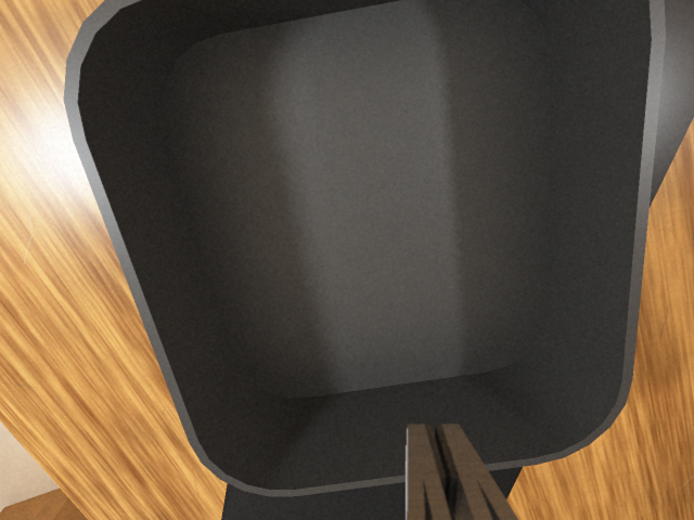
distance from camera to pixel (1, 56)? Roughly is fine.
Pixel (1, 56) sits 9 in from the camera.

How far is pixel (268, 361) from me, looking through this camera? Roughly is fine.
Along the camera's viewing axis, pixel (268, 361) is 11 in out.

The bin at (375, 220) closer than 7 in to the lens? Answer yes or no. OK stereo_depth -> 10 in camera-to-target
no

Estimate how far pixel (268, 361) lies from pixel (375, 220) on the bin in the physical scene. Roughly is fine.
The direct distance between pixel (375, 220) on the bin and pixel (268, 361) works out to 5 in.

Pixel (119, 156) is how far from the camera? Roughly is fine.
Seen from the camera, pixel (119, 156) lies at a depth of 7 in.

